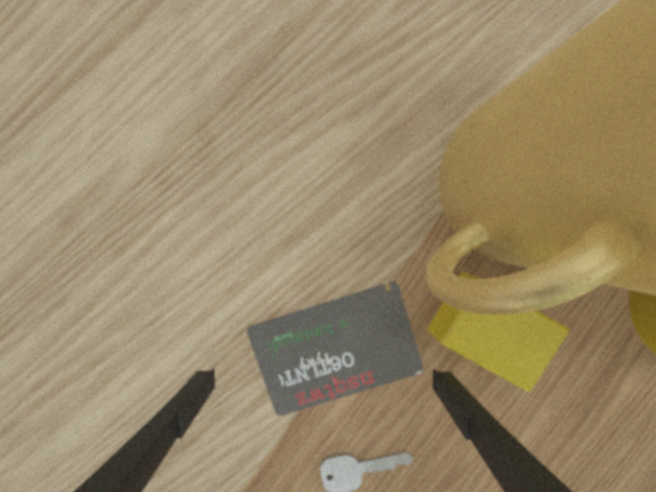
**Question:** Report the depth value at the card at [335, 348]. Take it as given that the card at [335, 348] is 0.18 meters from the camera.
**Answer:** 0.18 meters.

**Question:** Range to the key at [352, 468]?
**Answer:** Roughly 0.184 meters.

